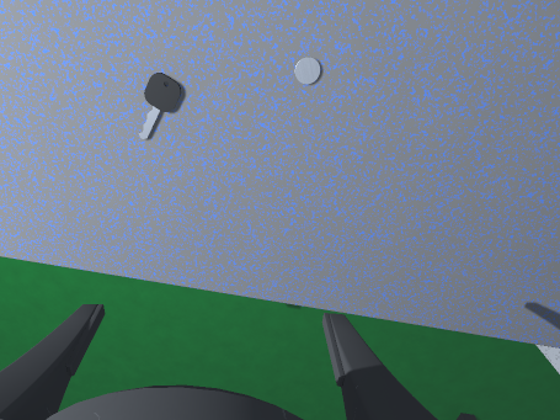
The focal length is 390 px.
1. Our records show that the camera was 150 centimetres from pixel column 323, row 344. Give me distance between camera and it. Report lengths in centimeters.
150 centimetres
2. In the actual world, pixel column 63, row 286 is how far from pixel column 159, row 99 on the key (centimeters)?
132.1 centimetres
